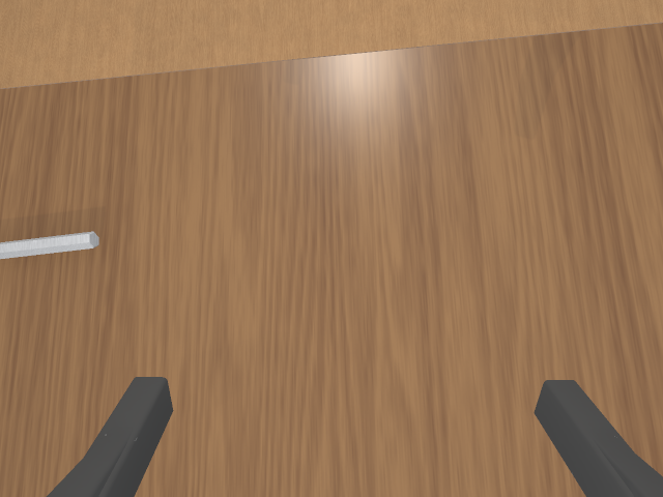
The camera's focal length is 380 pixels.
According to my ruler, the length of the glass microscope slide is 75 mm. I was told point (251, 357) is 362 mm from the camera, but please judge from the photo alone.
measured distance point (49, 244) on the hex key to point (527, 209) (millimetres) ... 221
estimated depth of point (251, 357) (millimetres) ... 169
